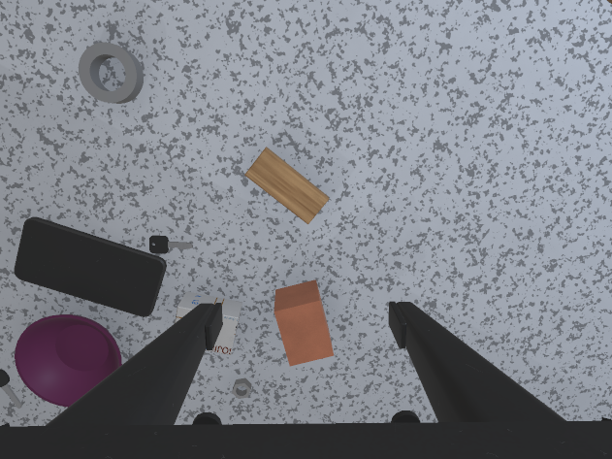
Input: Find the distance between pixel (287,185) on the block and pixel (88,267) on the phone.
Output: Approx. 22.7cm
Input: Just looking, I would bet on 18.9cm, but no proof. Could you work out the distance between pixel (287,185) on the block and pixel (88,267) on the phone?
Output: Approx. 22.7cm
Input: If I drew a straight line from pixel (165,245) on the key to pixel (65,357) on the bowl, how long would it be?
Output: Approx. 17.7cm
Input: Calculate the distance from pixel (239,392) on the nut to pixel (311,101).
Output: Approx. 33.6cm
